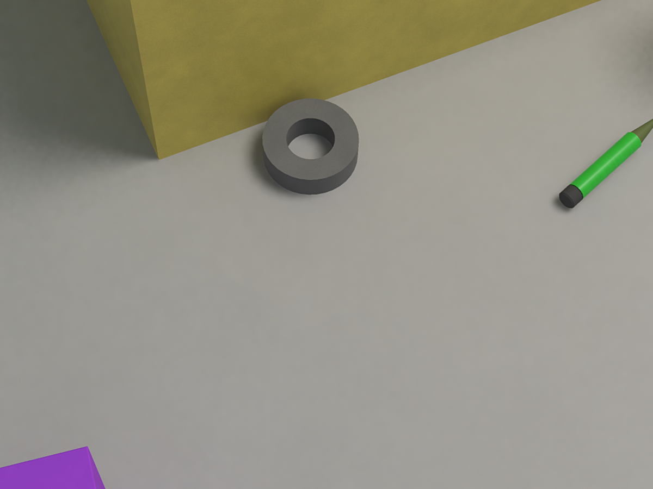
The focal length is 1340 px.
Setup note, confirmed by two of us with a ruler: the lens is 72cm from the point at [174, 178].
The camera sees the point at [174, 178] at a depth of 72cm.
